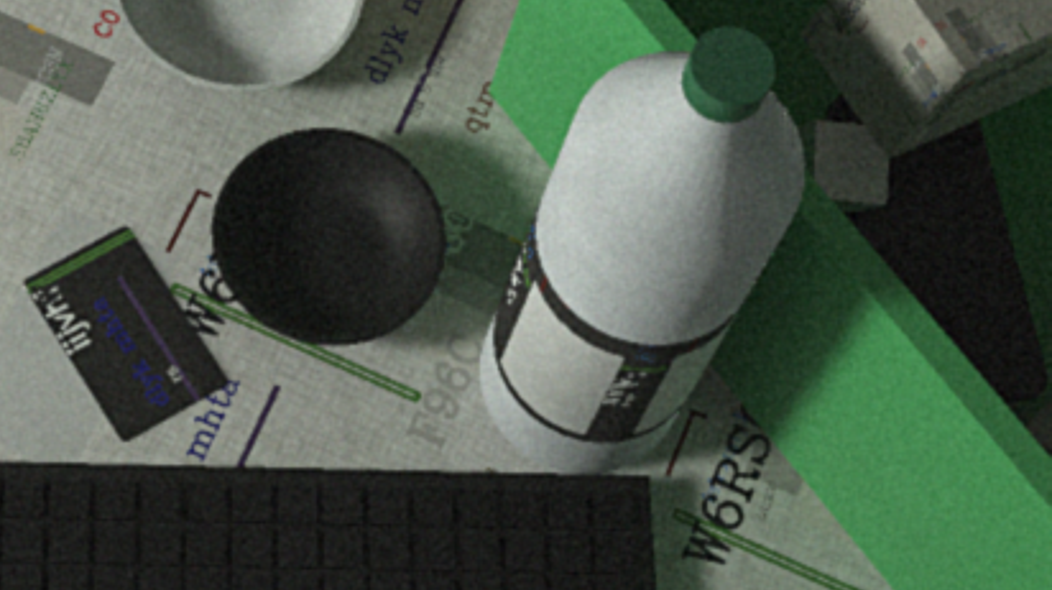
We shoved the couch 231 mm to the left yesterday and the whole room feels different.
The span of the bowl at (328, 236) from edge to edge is 101 mm.
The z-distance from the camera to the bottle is 1161 mm.
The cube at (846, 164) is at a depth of 1346 mm.
